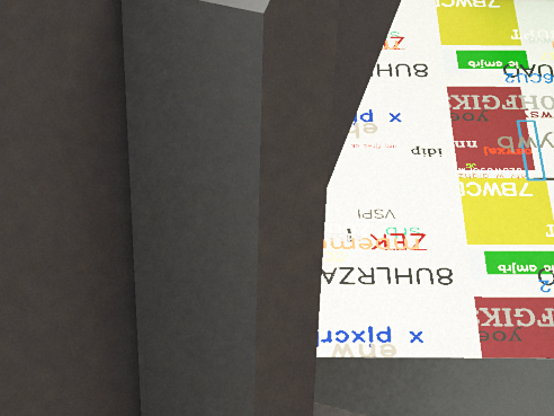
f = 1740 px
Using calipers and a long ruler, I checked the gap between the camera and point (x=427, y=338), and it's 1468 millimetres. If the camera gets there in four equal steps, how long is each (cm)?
36.7
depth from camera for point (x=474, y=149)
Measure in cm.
163.4
